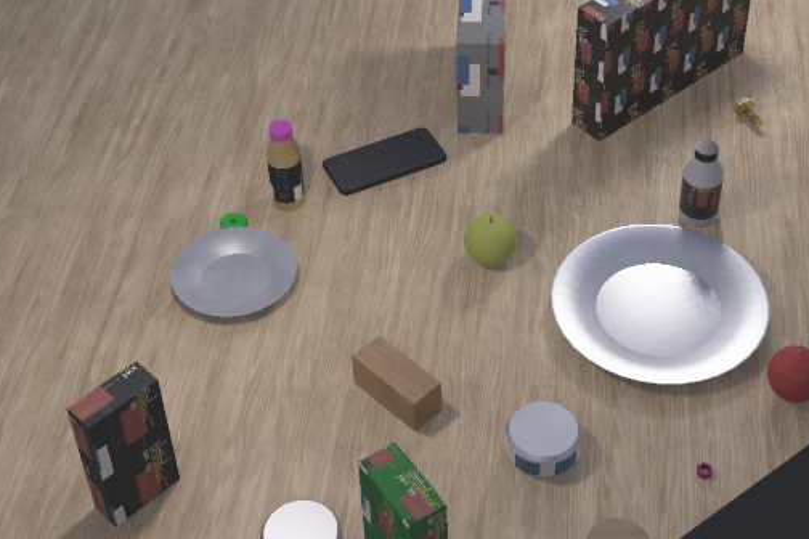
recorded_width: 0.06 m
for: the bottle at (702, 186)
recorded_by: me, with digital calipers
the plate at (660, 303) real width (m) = 0.32
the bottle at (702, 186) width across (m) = 0.06
